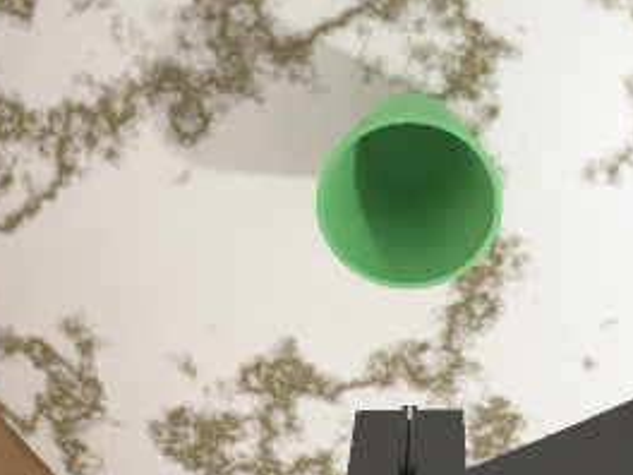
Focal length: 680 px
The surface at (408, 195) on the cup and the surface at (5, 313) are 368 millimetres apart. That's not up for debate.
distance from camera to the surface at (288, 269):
507 millimetres
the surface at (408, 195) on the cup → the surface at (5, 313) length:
368 millimetres
